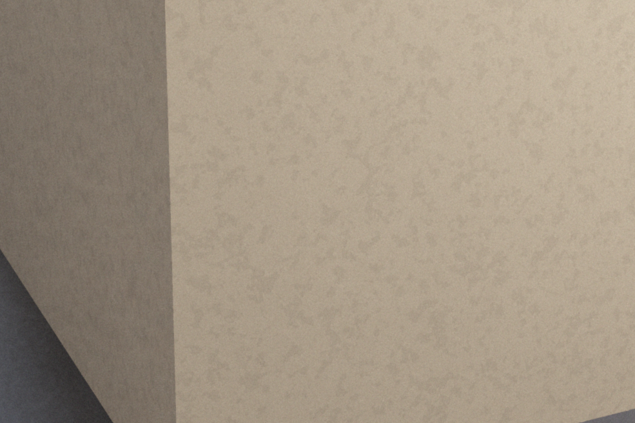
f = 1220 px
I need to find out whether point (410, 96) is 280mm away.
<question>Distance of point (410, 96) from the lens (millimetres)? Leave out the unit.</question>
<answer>367</answer>
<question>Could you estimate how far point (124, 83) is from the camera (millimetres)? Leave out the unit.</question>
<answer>369</answer>
